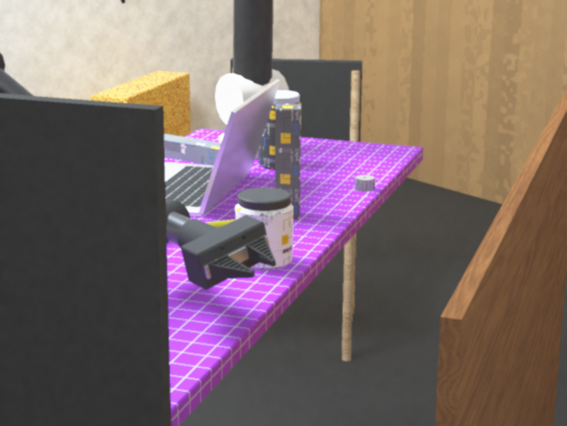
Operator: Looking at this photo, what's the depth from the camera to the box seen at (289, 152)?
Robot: 1.89 meters
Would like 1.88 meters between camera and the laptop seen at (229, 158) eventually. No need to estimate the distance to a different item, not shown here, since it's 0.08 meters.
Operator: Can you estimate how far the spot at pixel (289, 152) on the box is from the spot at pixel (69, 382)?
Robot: 0.76 meters
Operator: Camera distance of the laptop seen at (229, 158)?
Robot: 1.95 meters
